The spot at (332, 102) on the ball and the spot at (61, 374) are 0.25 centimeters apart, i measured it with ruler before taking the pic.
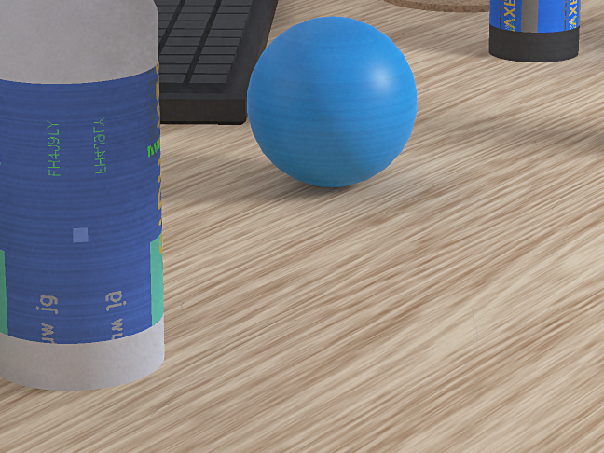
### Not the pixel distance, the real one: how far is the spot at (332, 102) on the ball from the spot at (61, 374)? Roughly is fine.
0.25 centimeters can't be right. It looks like about 21 centimeters.

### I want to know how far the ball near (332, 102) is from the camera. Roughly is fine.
79 centimeters, roughly.

